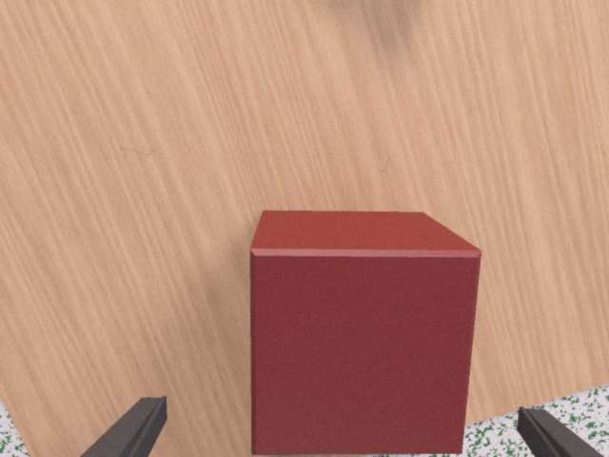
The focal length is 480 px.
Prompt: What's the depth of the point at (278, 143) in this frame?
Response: About 159 millimeters

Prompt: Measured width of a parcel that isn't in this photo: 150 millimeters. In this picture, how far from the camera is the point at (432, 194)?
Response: About 164 millimeters

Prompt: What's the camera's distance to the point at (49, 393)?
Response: About 176 millimeters

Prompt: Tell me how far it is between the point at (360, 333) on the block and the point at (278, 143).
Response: About 72 millimeters

